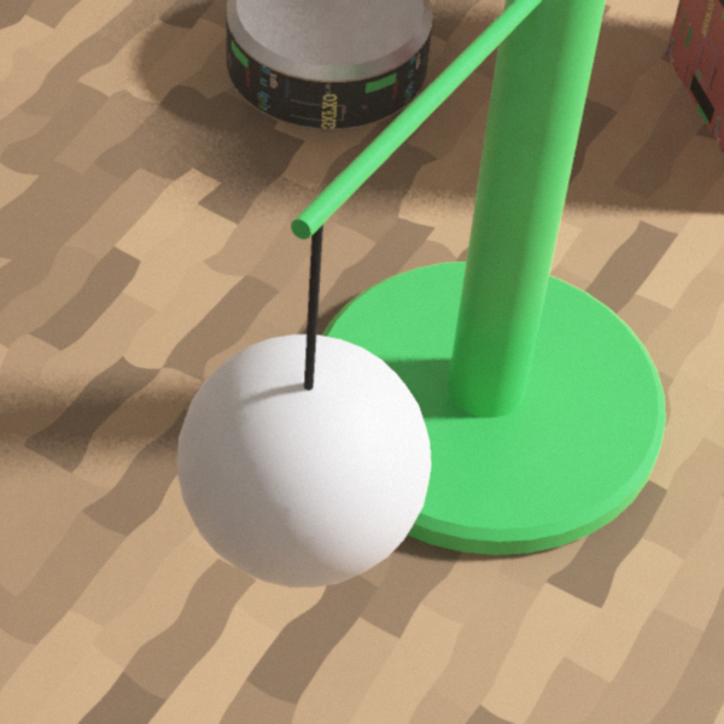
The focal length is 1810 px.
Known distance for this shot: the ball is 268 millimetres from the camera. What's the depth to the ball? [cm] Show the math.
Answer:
Distance from the camera ≈ 26.8 cm (as stated)
There's nothing to calculate: the depth is 26.8 cm.
